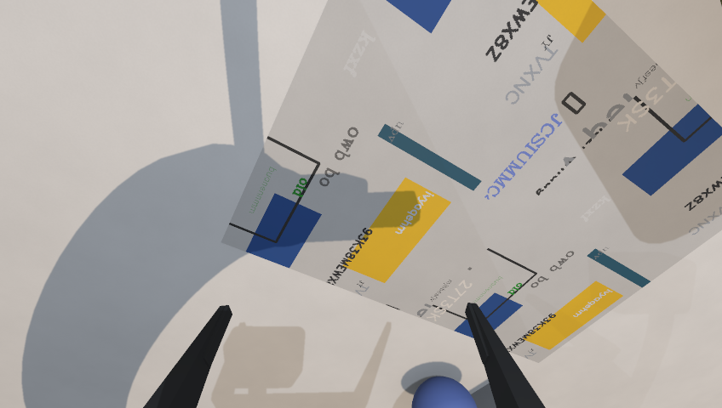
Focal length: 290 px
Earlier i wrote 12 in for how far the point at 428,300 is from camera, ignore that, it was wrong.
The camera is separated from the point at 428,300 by 9 in.
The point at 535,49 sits 6 in from the camera.
